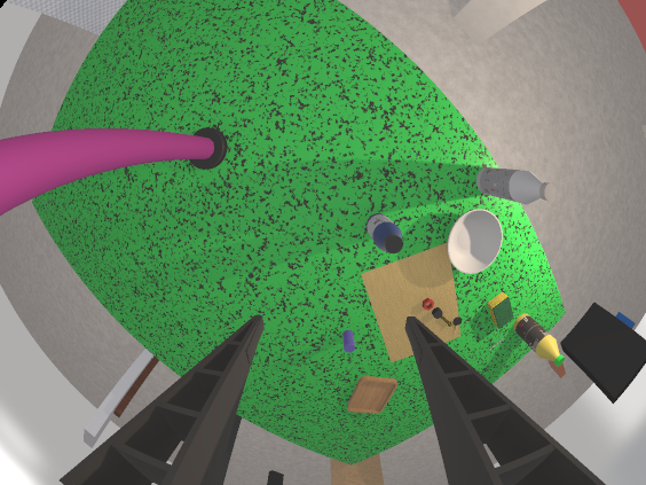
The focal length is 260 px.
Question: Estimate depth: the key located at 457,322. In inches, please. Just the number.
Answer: 23.4

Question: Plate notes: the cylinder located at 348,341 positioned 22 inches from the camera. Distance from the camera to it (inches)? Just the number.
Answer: 22

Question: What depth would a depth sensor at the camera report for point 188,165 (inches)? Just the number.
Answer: 19.5

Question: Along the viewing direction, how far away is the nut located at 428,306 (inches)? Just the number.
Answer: 22.5

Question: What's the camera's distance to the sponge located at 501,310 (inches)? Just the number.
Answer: 21.4

